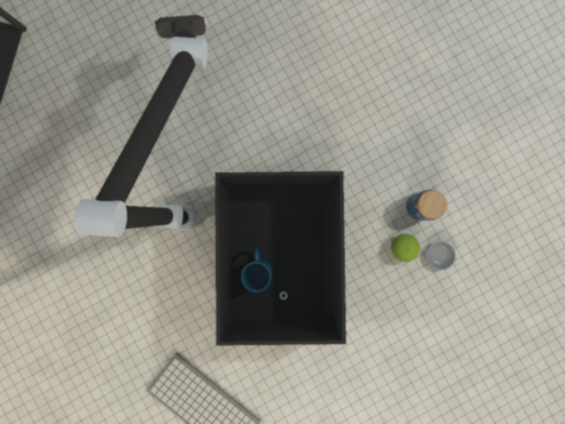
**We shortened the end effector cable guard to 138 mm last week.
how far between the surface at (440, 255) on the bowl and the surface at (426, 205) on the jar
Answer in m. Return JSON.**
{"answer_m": 0.187}

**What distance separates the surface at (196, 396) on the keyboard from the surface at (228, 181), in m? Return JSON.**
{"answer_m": 0.595}

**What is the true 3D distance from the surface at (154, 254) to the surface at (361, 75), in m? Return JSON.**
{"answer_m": 0.772}

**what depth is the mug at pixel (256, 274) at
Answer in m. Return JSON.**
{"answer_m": 1.25}

